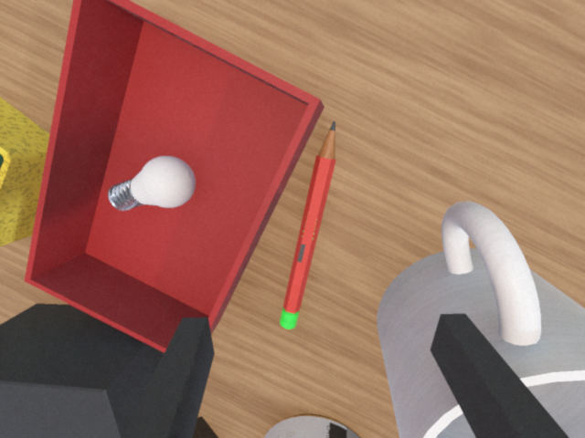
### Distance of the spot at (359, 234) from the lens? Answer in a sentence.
The z-distance from the camera to the spot at (359, 234) is 151 millimeters.

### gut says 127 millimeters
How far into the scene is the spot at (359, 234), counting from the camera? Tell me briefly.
The spot at (359, 234) sits 151 millimeters from the camera.

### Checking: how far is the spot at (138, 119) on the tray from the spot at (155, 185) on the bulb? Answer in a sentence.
As the crow flies, the spot at (138, 119) on the tray to the spot at (155, 185) on the bulb is 43 millimeters.

